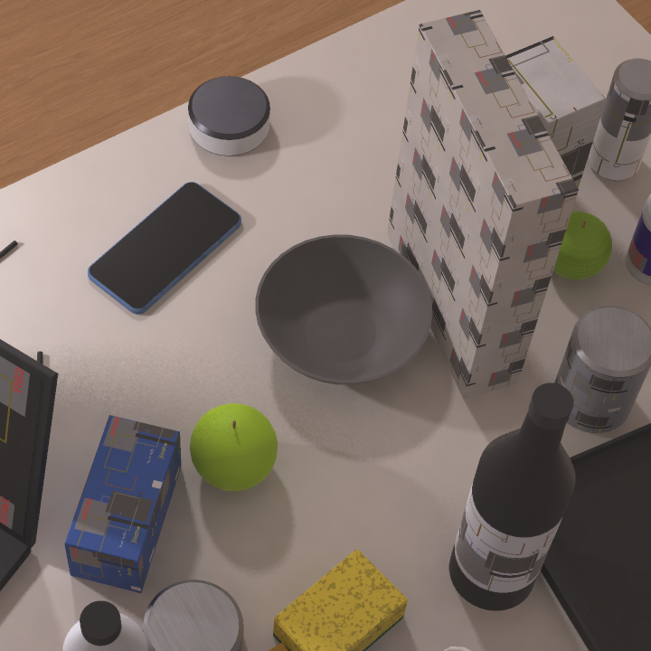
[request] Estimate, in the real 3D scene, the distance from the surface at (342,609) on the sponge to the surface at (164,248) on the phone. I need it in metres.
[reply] 0.43 m.
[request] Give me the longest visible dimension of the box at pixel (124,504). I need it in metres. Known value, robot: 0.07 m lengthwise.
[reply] 0.07 m.
